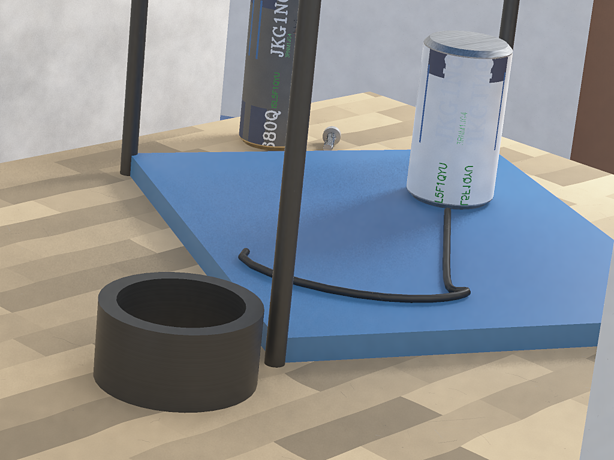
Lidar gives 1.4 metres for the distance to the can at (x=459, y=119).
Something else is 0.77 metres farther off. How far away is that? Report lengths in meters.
2.17 metres

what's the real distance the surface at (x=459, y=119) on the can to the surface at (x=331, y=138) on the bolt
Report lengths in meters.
0.21 metres

